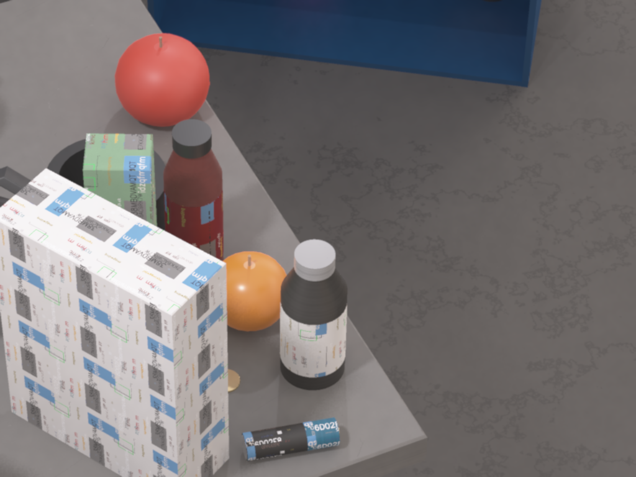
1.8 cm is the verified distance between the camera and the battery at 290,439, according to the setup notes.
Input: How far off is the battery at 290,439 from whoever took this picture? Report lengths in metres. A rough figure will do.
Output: That 1.8 cm doesn't fit this picture. I'd estimate 1.8 m.
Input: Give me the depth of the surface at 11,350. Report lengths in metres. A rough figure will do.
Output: Approximately 1.8 m
